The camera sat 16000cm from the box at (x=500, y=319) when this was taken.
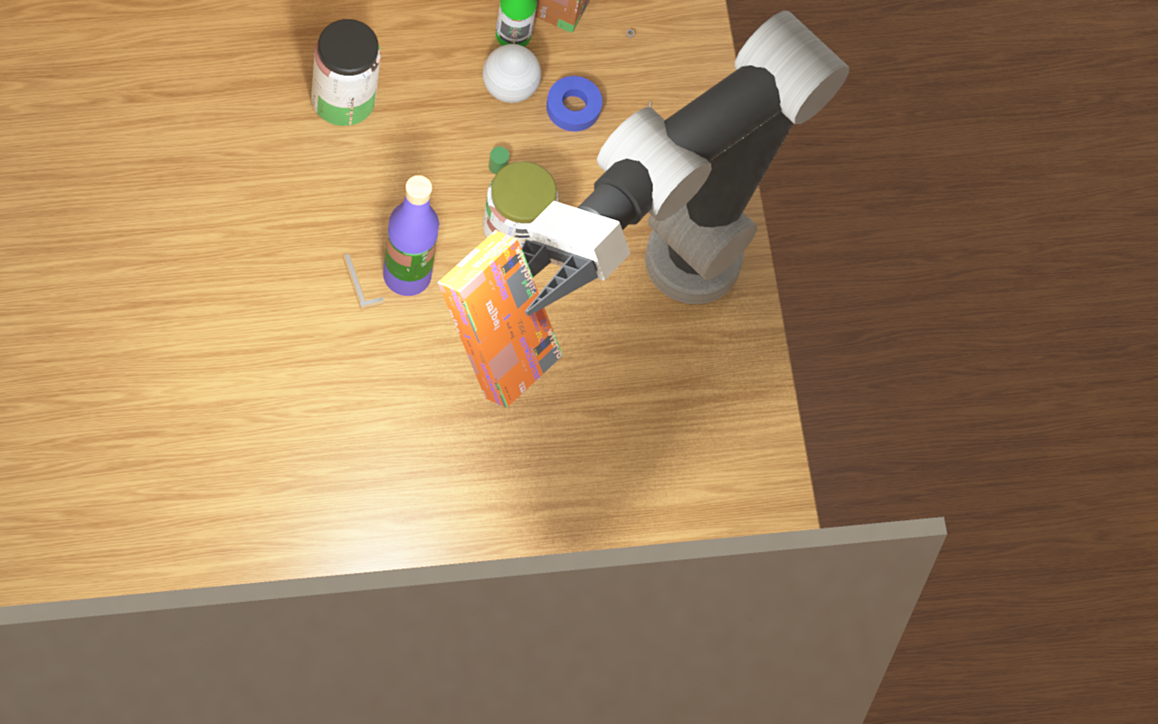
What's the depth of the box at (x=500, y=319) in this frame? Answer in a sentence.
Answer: About 475cm, going by the photo. Is 16000cm a typo?
